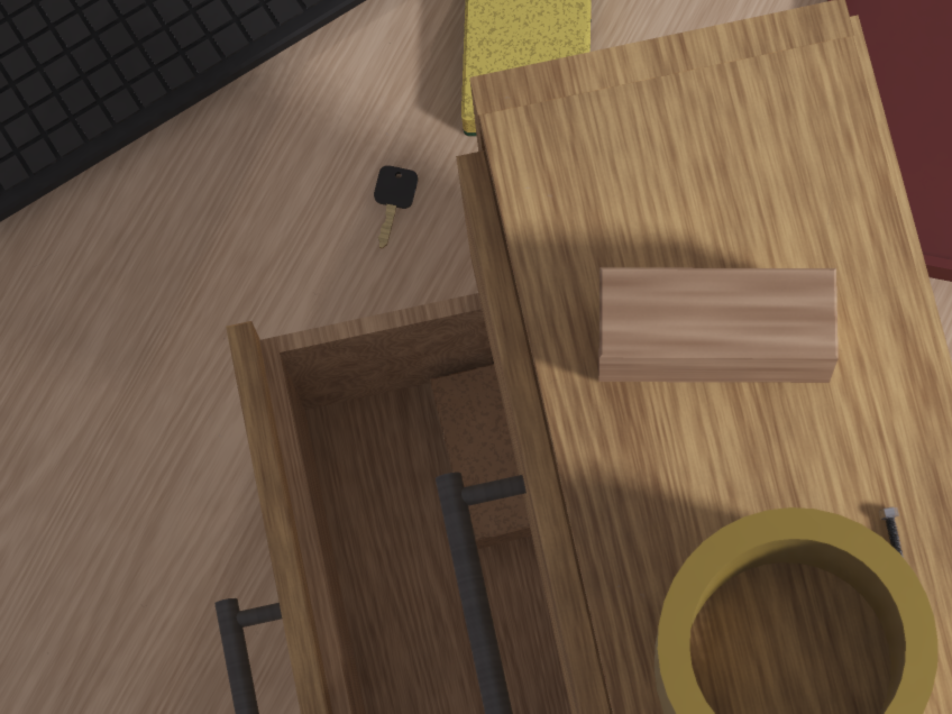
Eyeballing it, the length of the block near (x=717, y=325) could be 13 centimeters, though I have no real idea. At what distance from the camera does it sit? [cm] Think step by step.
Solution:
Actual size ≈ 8.7 cm
Endpoints: (599, 324), (836, 325)
Size in the image = √((836 − 599)² + (325 − 324)²) = 237 px
Focal length ≈ 2630 px
Depth = focal length × actual size / size in the image = 2630 × 8.7 / 237 = 96.5 cm
